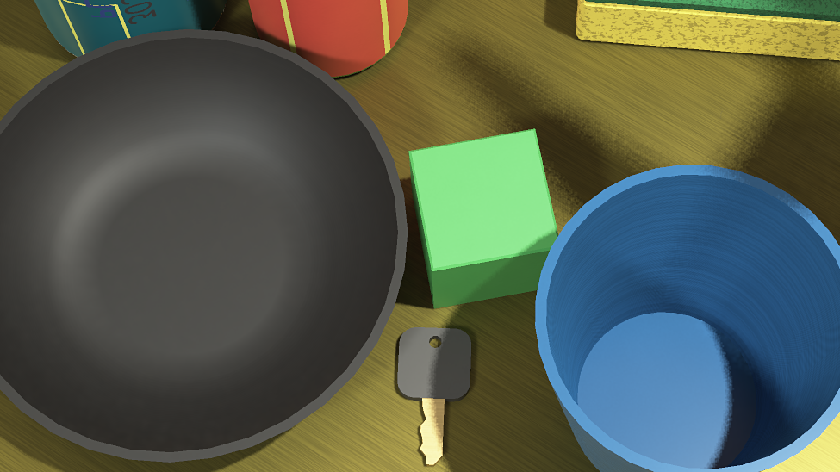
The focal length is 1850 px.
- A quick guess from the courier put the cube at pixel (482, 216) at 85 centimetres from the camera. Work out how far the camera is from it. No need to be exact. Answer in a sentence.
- Its depth is about 57 centimetres.
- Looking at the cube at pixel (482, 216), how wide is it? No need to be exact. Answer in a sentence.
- My estimate is 4 centimetres.
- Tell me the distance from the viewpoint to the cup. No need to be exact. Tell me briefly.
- Approximately 59 centimetres.
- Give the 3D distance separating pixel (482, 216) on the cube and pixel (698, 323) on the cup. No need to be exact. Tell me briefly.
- Somewhere around 8 centimetres.
